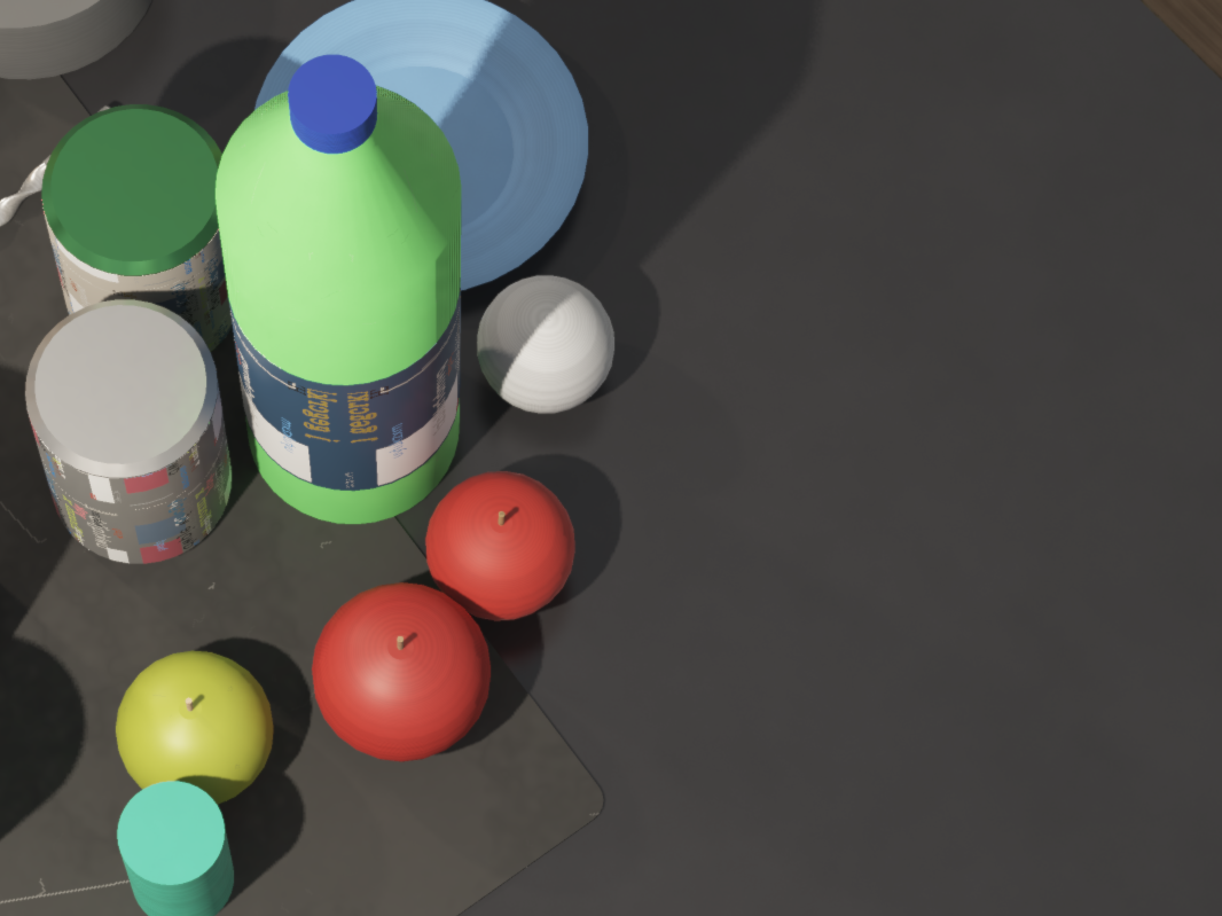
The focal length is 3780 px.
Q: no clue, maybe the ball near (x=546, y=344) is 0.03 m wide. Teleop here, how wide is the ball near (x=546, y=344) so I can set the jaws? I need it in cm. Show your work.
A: Distance from the camera ~ 154.2 cm
Opposite edges: (477, 344), (613, 344)
Apparent span = 613 - 477 = 136 px
Real span = distance from the camera * apparent span / focal length = 154.2 * 136 / 3780 = 5.5 cm
